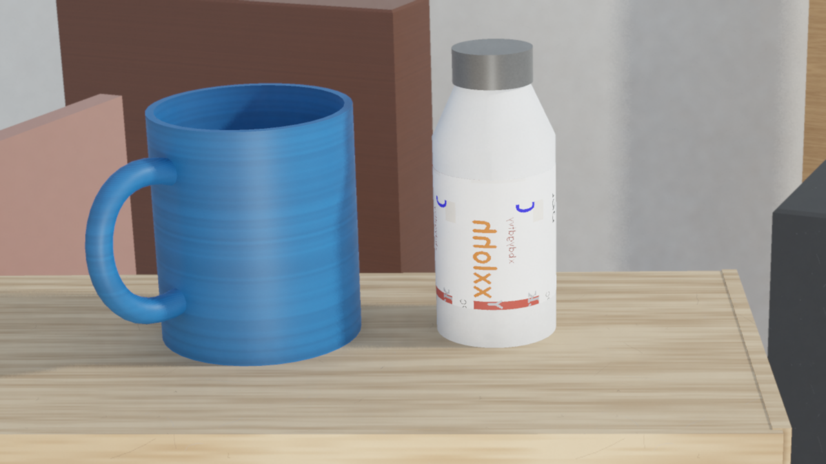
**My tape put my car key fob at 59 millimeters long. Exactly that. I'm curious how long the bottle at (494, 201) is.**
The true length of the bottle at (494, 201), not its pixel size, is 115 millimeters.

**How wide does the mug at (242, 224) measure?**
In reality, the mug at (242, 224) is 103 millimeters wide.

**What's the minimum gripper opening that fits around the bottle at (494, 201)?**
The span of the bottle at (494, 201) from edge to edge is 45 millimeters.

